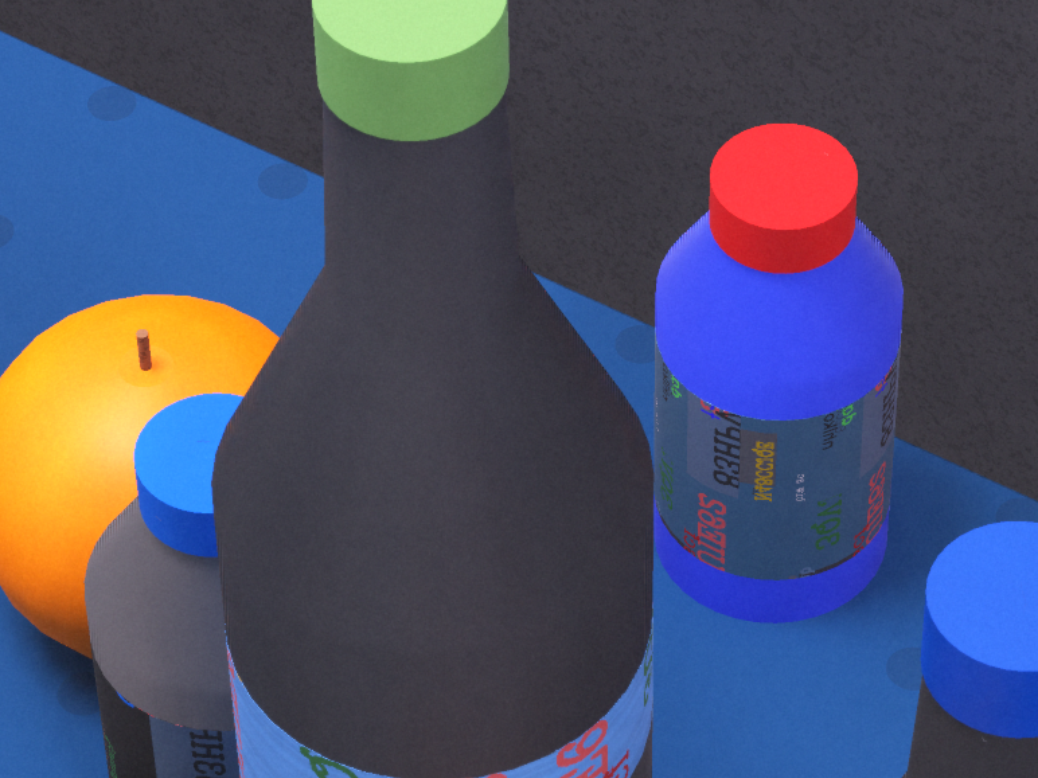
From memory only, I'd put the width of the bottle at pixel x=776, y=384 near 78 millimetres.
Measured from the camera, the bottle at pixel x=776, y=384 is 961 millimetres away.
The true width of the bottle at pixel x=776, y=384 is 51 millimetres.
